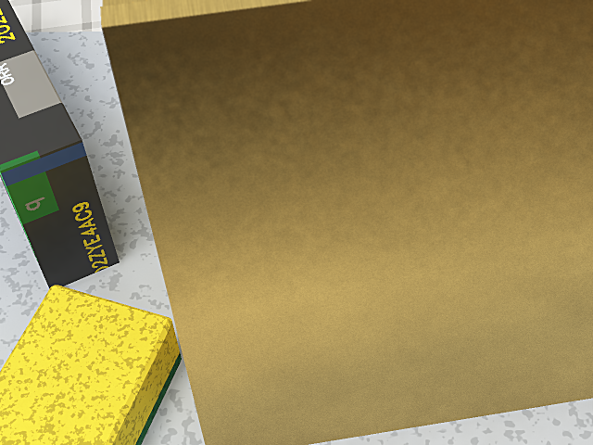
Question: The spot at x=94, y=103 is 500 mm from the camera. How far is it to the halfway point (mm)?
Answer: 250 mm

